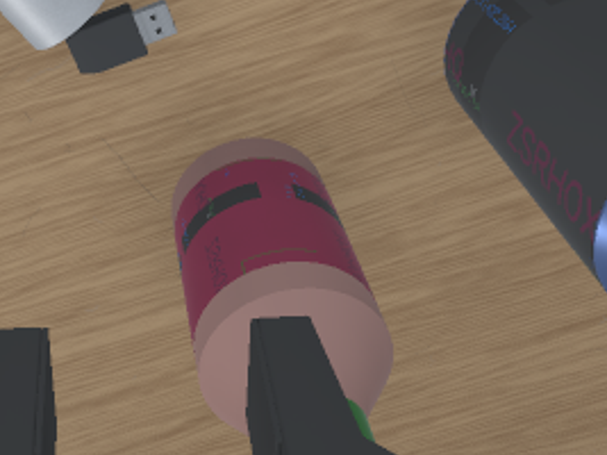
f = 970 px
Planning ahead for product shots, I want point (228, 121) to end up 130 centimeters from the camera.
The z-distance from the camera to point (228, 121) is 35.8 centimeters.
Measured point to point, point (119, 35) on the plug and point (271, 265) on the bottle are 9.4 centimeters apart.
